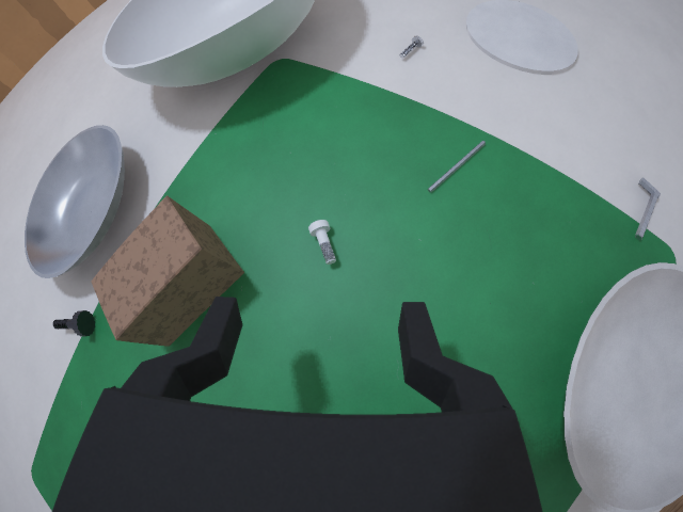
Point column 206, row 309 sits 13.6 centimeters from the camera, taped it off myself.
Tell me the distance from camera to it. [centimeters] 13.6 cm.
